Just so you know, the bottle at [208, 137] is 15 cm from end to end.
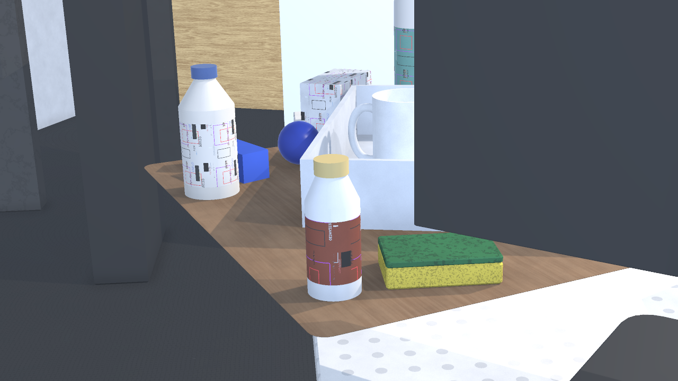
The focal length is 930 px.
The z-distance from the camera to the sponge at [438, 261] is 79 cm.
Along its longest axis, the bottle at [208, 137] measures 15 cm.
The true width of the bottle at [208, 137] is 6 cm.
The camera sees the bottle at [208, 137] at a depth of 102 cm.
